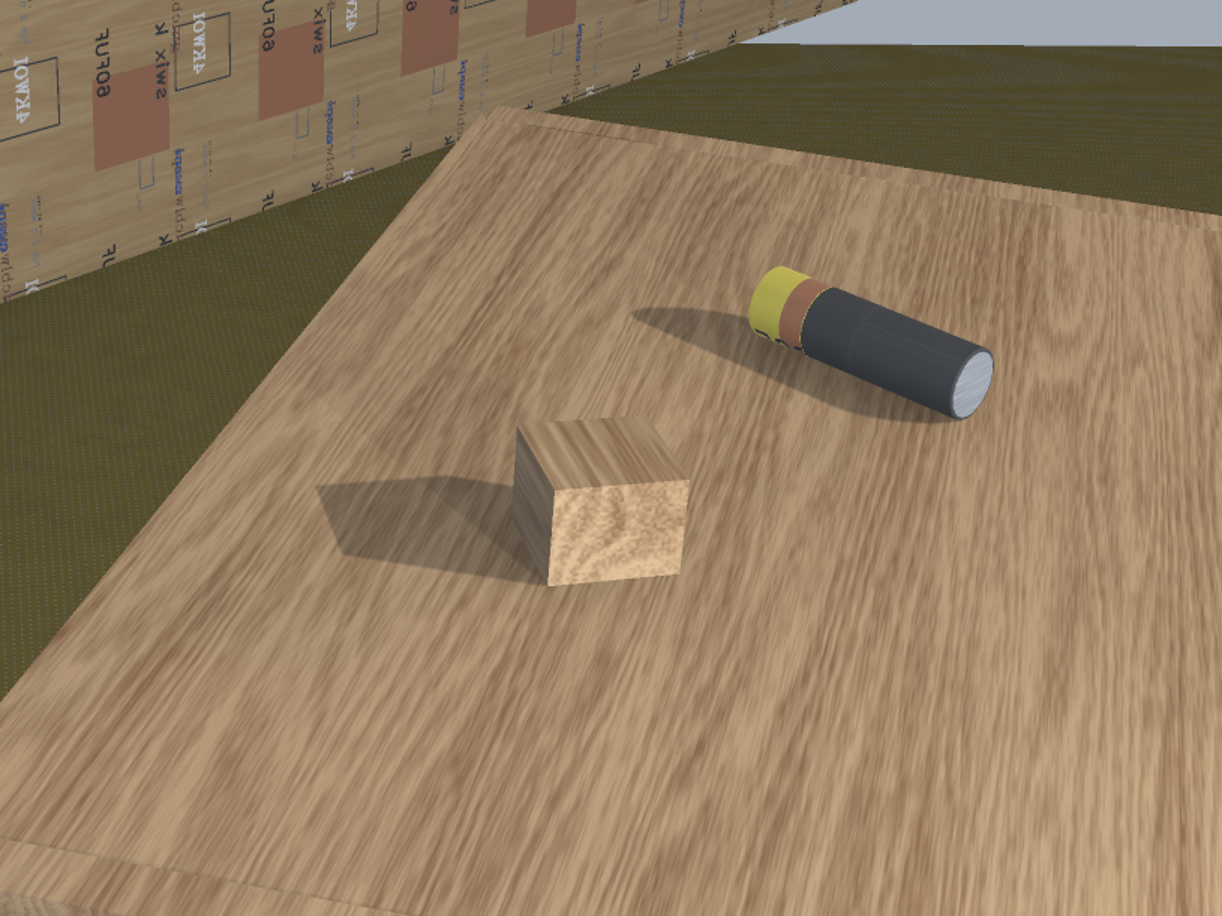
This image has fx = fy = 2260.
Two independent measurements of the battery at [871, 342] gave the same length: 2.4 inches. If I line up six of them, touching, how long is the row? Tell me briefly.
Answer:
That would be 14.4 inches.
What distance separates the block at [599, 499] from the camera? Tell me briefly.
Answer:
17 inches from the camera.
